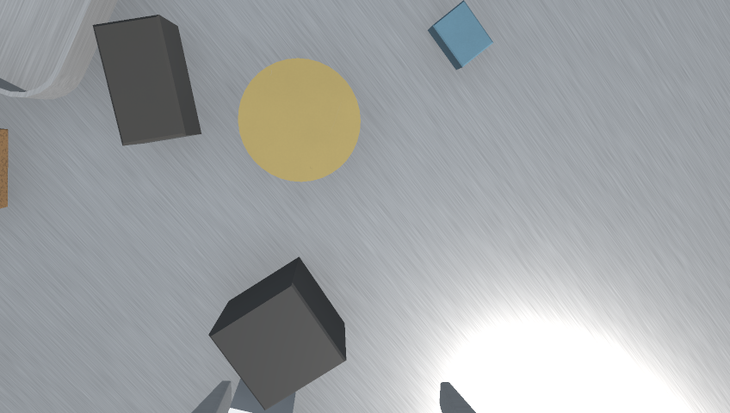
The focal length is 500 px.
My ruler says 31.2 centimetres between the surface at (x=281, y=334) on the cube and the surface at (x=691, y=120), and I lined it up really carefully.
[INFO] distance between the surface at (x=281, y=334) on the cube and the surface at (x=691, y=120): 31.2 centimetres
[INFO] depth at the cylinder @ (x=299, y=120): 26.2 centimetres
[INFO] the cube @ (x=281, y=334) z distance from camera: 29.2 centimetres
